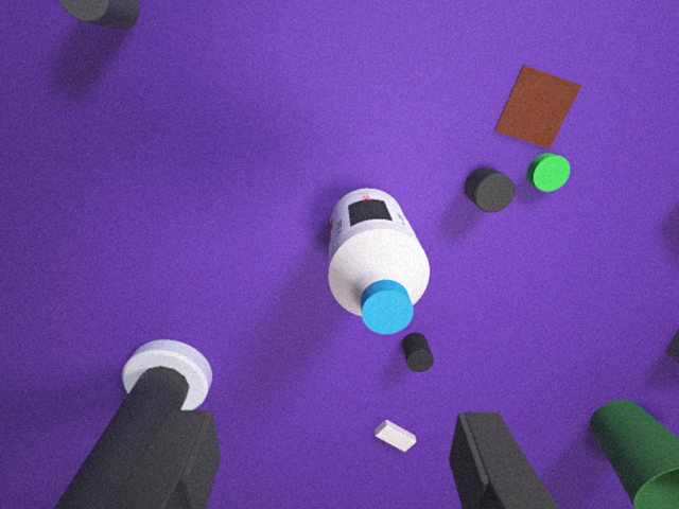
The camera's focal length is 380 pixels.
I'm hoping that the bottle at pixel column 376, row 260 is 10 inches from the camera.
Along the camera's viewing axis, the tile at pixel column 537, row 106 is 12 inches out.
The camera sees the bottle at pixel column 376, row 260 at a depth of 9 inches.
